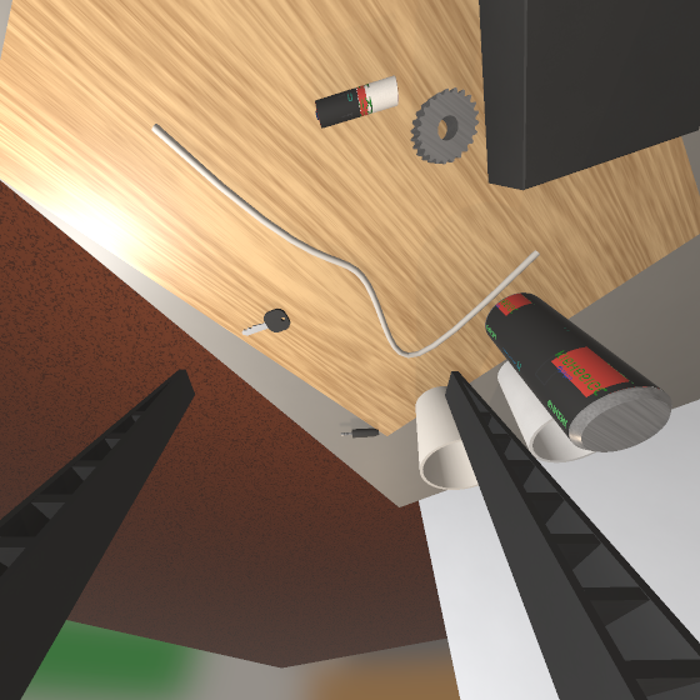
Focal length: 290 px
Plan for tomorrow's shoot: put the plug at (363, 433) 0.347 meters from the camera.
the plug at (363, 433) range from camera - 0.353 meters.
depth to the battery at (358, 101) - 0.174 meters.
